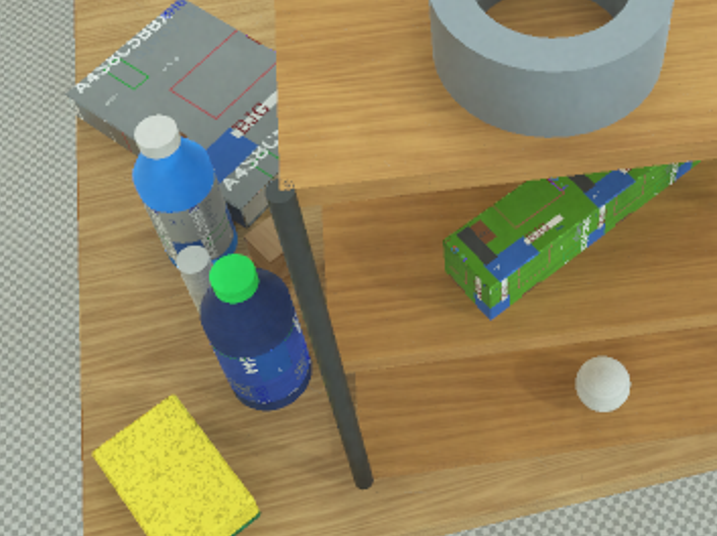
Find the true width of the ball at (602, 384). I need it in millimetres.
Something like 38 mm.
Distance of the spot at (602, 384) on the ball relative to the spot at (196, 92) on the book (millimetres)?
About 446 mm apart.
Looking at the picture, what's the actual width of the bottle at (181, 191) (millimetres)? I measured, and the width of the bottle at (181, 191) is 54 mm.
Using the given value, 54 mm.
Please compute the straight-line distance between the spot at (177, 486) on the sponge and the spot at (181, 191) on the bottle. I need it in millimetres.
208 mm
